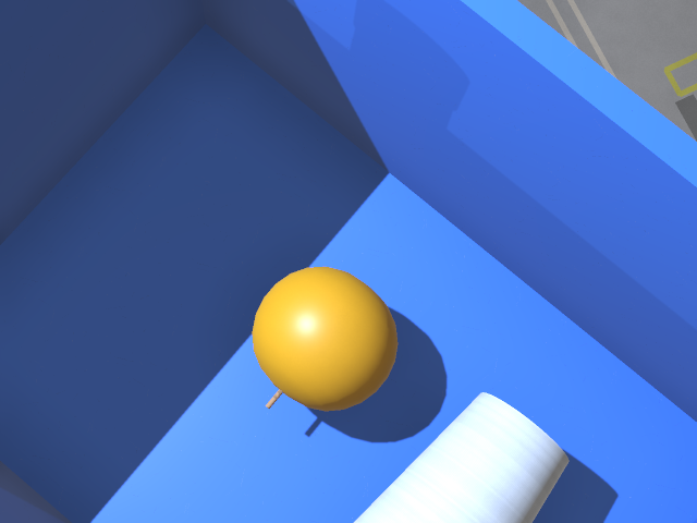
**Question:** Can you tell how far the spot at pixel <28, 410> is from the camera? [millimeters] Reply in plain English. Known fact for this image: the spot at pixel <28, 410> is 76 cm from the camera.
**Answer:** The z-distance from the camera to the spot at pixel <28, 410> is 760 millimeters.

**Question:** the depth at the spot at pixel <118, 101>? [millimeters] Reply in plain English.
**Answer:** The spot at pixel <118, 101> is at a depth of 781 millimeters.

